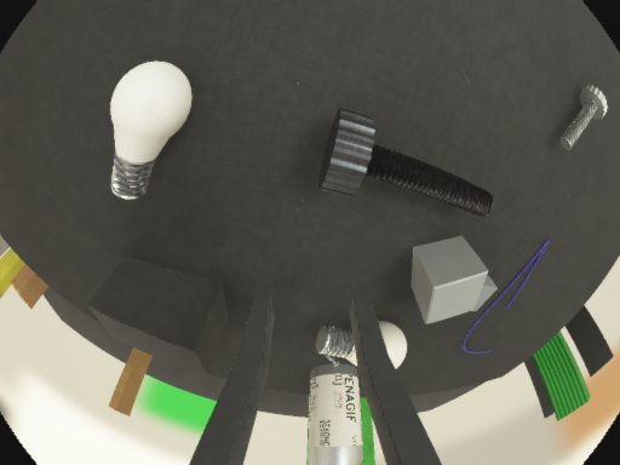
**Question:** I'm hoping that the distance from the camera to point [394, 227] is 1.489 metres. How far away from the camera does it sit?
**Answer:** Approx. 0.137 metres.

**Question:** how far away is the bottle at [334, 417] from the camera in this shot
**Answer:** Approx. 0.19 metres.

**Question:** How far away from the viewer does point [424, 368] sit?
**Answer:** Approx. 0.279 metres.

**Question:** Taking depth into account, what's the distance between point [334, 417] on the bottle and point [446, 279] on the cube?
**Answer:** Approx. 0.204 metres.

